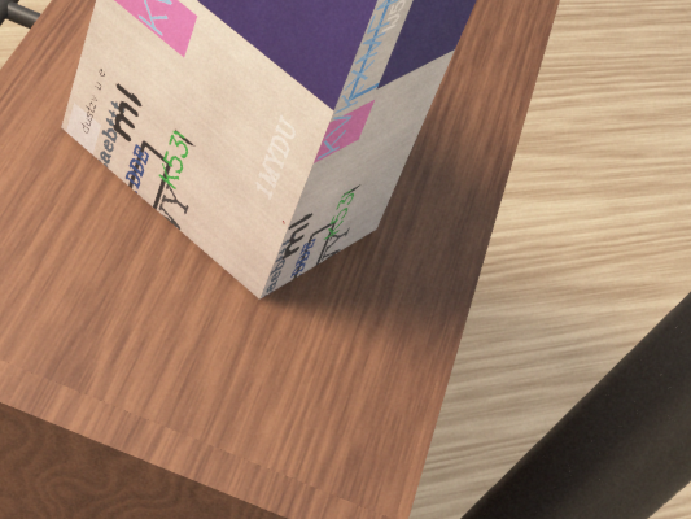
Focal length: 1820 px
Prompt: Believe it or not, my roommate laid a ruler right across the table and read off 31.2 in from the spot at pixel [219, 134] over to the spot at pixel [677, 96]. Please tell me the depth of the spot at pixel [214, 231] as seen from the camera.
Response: 17.9 in

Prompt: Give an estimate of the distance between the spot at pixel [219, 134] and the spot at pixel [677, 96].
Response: 31.2 in

